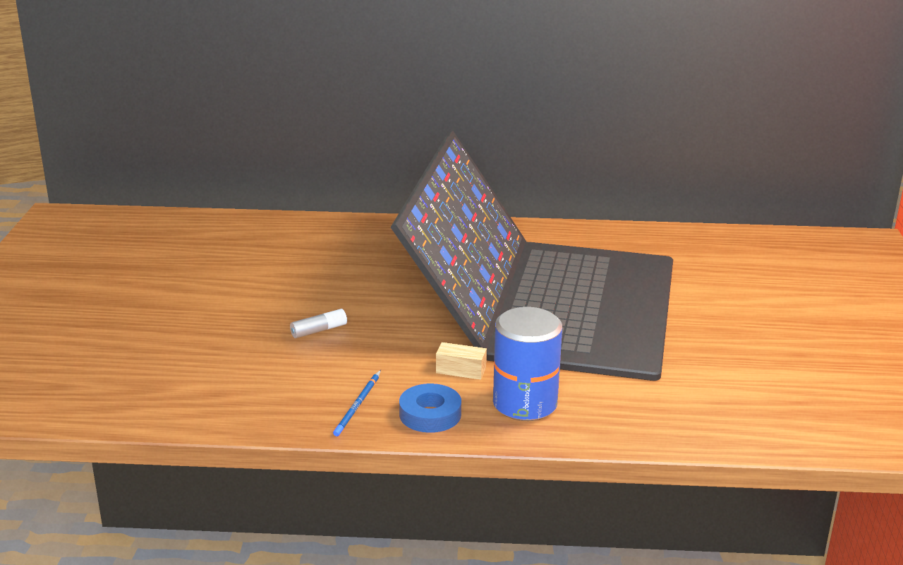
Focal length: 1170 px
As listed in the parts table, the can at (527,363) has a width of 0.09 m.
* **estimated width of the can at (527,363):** 0.09 m
